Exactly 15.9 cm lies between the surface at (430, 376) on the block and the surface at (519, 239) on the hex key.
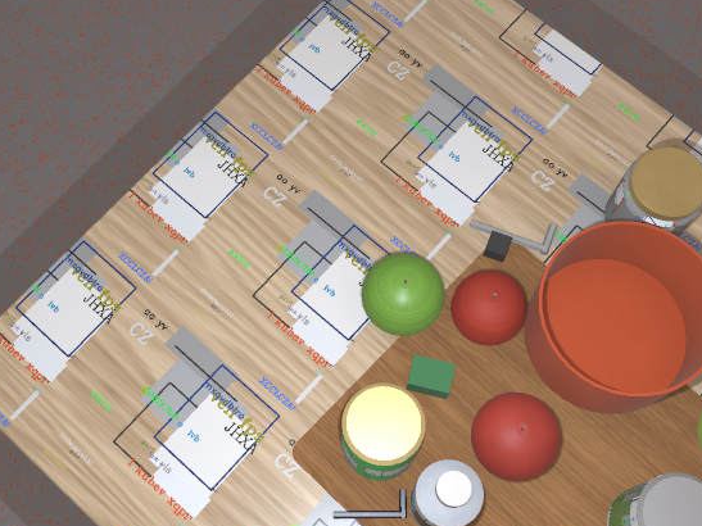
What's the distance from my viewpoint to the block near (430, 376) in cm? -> 85.9 cm.
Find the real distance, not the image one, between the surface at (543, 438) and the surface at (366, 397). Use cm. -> 14.7 cm.
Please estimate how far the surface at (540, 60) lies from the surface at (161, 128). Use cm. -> 75.9 cm.
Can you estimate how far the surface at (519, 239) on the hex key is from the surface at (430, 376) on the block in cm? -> 15.9 cm.
